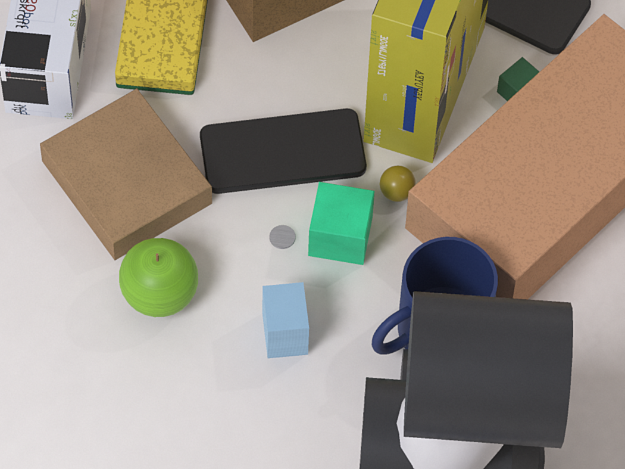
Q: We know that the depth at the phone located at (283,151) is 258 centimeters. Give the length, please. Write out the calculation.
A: Depth: about 258.0 cm, as given
Opposite edges: (203, 160), (362, 141)
Span in pixels = sqrt((362 - 203)^2 + (160 - 141)^2) = 160 px
Focal length: about 2890 px
Real span = depth * span in pixels / focal length = 258.0 * 160 / 2890 = 14.3 cm
